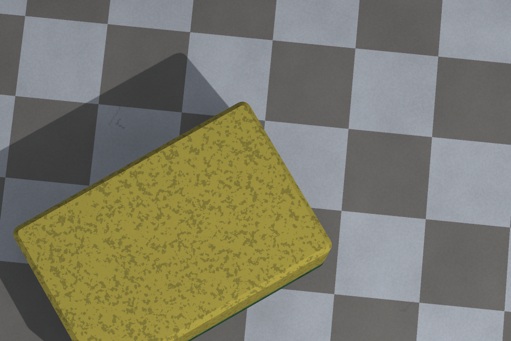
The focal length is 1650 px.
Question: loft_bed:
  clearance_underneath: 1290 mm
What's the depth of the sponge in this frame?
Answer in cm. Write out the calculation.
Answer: Physical size ≈ 7.1 cm
Edges: (129, 164), (220, 323)
Size in pixels = √((220 − 129)² + (323 − 164)²) = 183 px
Depth = focal length × physical size ÷ size in pixels = 1650 × 7.1 ÷ 183 = 64.0 cm
